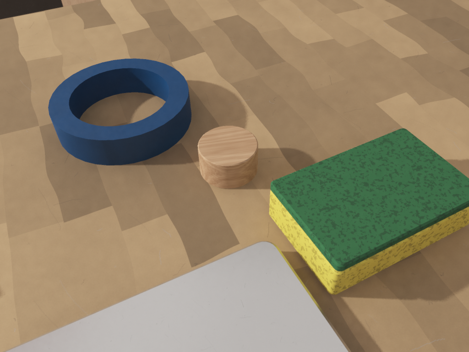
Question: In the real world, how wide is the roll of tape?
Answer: 0.1 metres

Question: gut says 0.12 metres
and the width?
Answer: 0.1 metres

